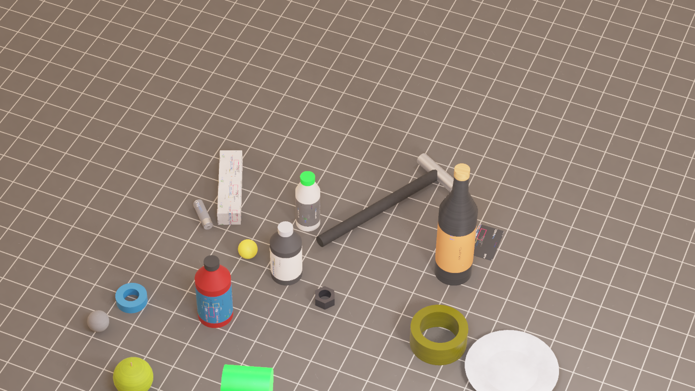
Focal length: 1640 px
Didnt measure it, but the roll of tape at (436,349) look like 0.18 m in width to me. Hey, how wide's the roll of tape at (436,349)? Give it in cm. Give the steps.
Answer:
Depth ≈ 315.5 cm
Endpoints: (410, 333), (467, 336)
Size in pixels = √((467 − 410)² + (336 − 333)²) = 57 px
Physical size = depth × size in pixels / focal length = 315.5 × 57 / 1640 = 11.0 cm
